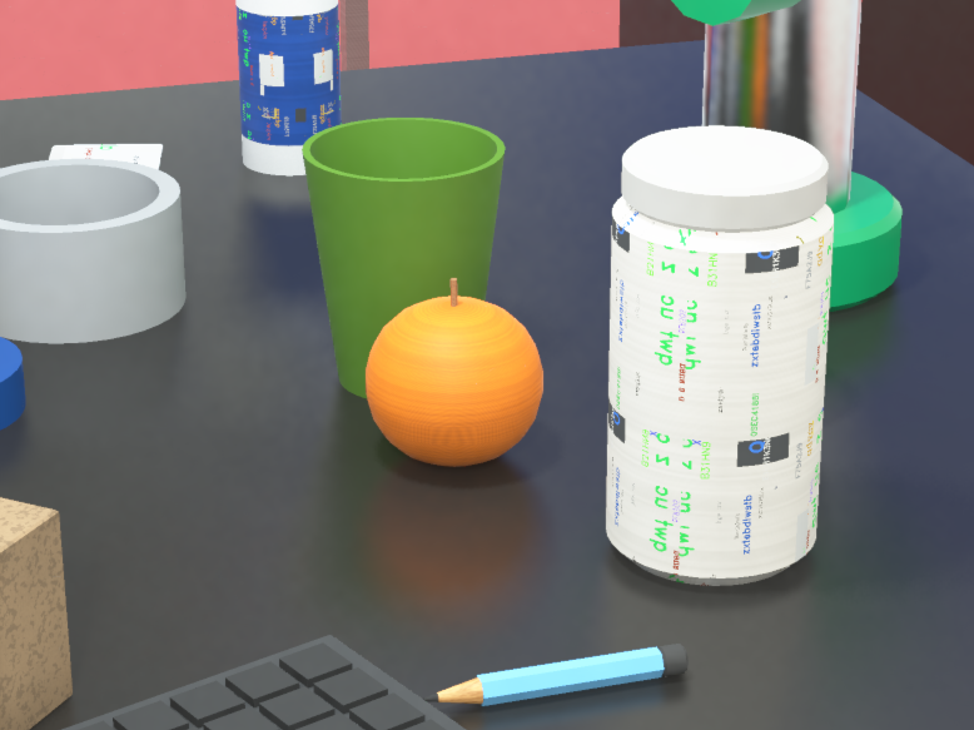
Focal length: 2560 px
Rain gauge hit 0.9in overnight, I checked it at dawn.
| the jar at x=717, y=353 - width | 2.8in |
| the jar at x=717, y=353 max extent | 6in |
